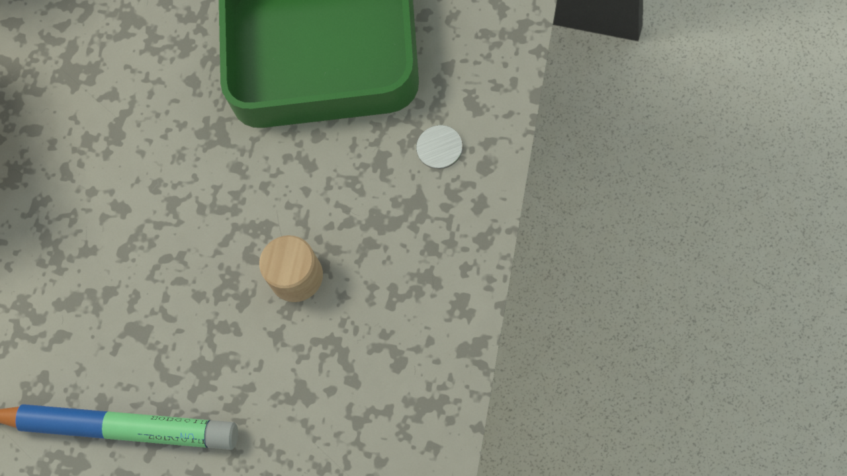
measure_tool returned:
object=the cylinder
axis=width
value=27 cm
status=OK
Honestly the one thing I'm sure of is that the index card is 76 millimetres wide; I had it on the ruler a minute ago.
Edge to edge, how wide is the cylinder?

27 cm can't be right. It looks like about 27 millimetres.

